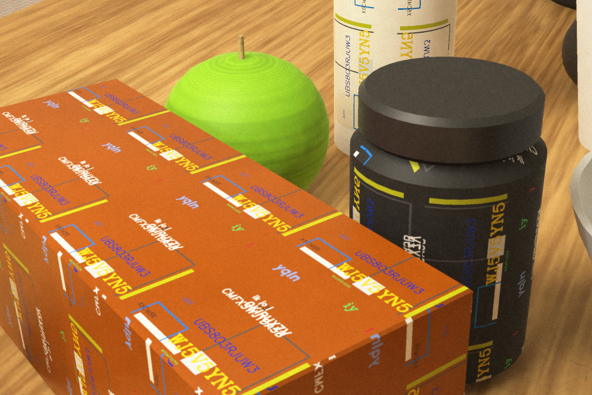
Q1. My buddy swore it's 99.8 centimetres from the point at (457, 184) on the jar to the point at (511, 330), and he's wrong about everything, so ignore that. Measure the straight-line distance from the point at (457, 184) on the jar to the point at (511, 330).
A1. about 6.2 centimetres

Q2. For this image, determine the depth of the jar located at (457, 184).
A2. about 26.4 centimetres

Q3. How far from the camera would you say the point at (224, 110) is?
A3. about 37.5 centimetres

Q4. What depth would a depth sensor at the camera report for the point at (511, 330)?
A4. about 29.7 centimetres

